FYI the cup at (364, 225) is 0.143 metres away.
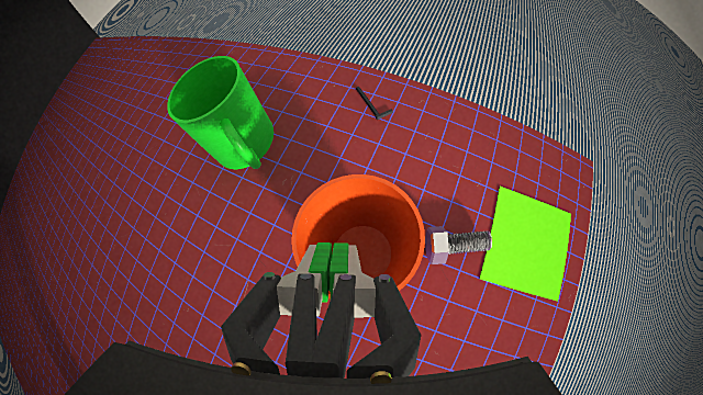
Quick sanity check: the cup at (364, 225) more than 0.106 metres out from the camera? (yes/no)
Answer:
Yes
